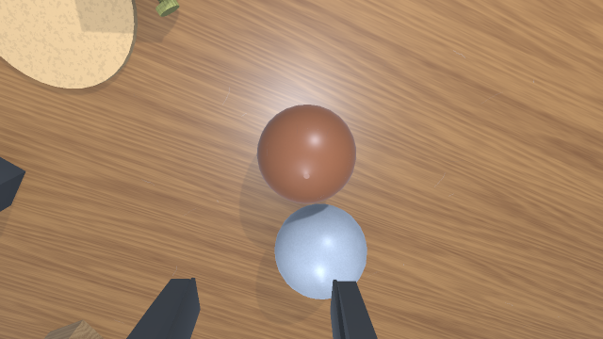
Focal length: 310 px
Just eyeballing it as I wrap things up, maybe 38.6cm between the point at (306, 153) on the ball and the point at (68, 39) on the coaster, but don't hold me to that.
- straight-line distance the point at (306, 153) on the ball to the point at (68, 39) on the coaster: 15.4cm.
